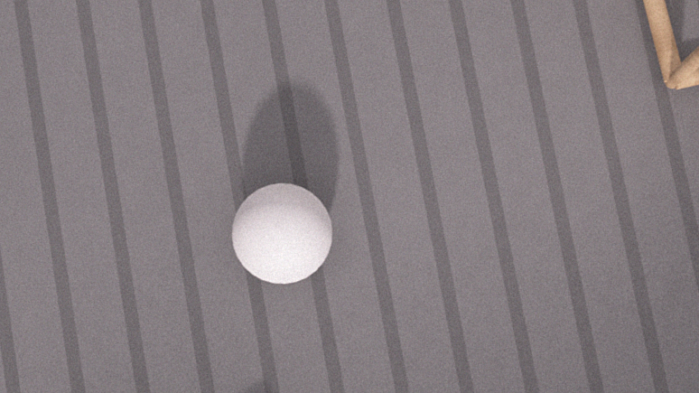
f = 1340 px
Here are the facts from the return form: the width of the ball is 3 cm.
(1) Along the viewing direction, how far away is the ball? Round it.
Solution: 40 cm
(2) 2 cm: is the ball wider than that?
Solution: yes
